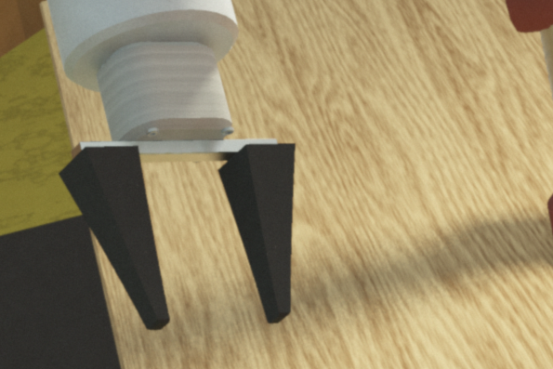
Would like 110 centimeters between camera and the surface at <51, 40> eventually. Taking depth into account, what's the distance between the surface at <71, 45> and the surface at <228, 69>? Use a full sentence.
Measured in 3D, the distance from the surface at <71, 45> to the surface at <228, 69> is 95 centimeters.

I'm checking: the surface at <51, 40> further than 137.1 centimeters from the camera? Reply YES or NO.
YES.

